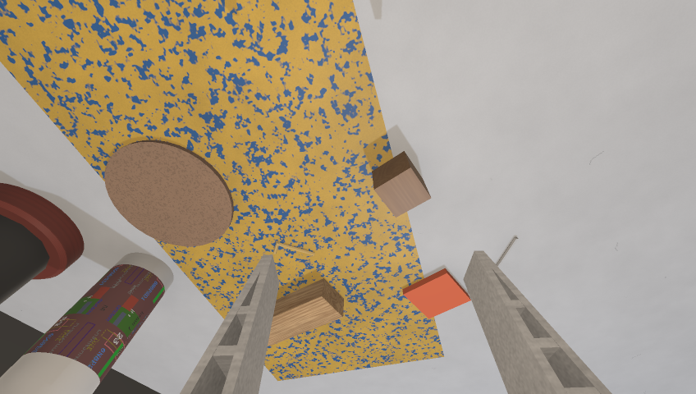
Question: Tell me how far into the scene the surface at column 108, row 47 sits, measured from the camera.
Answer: 16.8cm

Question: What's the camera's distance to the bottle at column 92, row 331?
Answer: 19.6cm

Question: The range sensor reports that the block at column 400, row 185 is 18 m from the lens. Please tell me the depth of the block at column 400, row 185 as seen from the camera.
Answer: About 18.1cm, going by the photo. Is 18 m a typo?

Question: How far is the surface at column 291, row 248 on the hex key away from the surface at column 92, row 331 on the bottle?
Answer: 14.8cm

